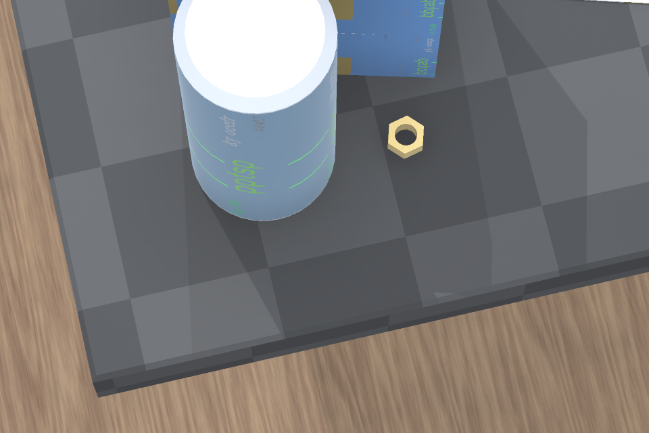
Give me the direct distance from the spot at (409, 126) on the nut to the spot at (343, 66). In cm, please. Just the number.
3.3
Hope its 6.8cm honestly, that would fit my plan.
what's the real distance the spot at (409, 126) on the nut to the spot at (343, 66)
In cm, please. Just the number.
3.3
